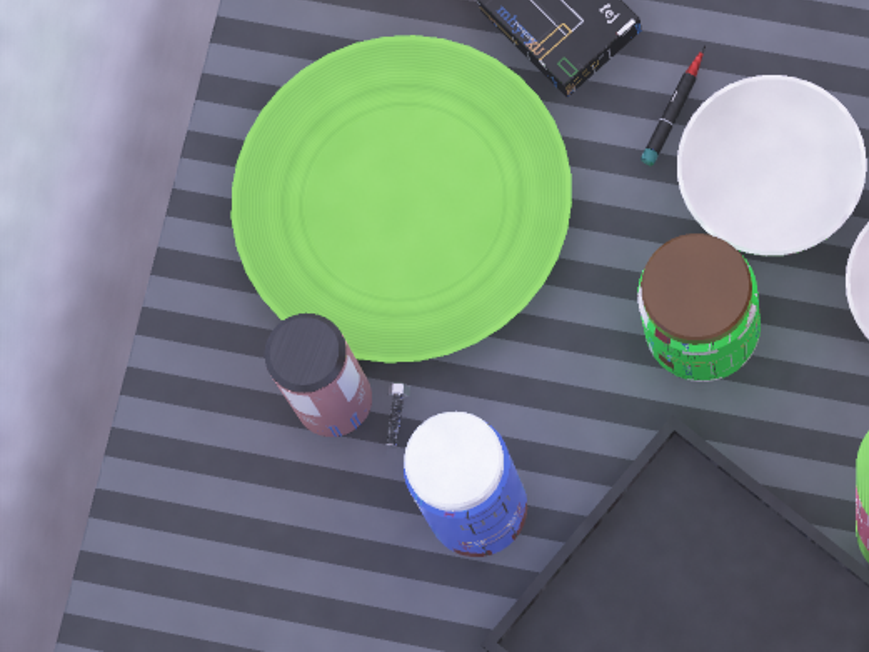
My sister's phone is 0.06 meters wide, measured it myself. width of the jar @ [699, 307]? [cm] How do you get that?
Depth ≈ 222.2 cm
Edges: (643, 318), (757, 295)
Size in pixels = √((757 - 643)² + (318 - 295)²) = 116 px
Focal length ≈ 3410 px
Real size = depth × size in pixels / focal length = 222.2 × 116 / 3410 = 7.6 cm
